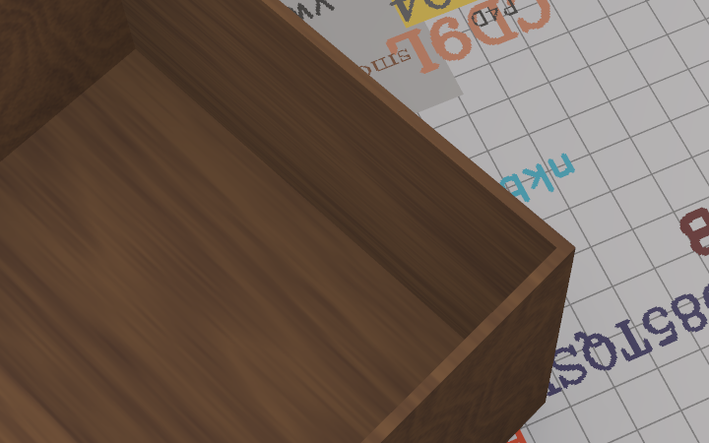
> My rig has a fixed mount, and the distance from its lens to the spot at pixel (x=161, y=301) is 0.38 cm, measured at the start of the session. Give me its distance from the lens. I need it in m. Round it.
0.38 cm can't be right. It looks like about 0.38 m.
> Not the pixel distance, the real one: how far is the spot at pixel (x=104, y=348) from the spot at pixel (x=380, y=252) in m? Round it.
It's about 0.06 m.
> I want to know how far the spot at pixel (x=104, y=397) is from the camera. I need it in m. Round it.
Close to 0.37 m.
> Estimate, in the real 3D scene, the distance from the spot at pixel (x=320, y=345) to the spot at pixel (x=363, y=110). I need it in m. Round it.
Just about 0.07 m.
